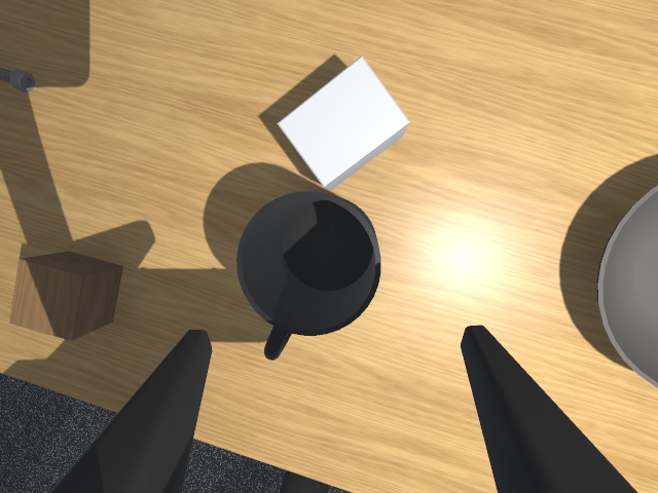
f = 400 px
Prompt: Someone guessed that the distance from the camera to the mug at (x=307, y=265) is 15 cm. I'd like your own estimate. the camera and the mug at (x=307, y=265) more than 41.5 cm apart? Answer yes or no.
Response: no

